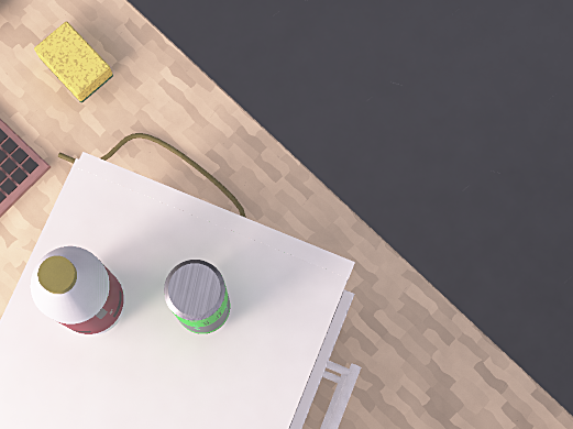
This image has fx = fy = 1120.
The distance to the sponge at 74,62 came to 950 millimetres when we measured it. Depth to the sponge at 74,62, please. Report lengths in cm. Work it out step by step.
Depth ≈ 95.0 cm (given)
Answer: 95.0 cm
